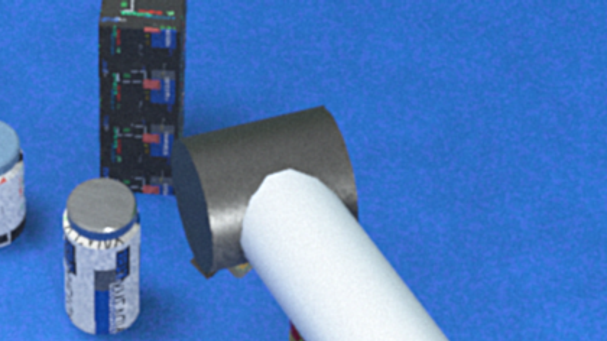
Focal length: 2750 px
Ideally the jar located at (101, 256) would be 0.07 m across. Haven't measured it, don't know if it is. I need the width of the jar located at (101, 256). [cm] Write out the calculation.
Depth ≈ 220.1 cm
Edge pixels: (65, 256), (139, 256)
Size in pixels = 139 - 65 = 74 px
Actual size = depth × size in pixels / focal length = 220.1 × 74 / 2750 = 5.9 cm
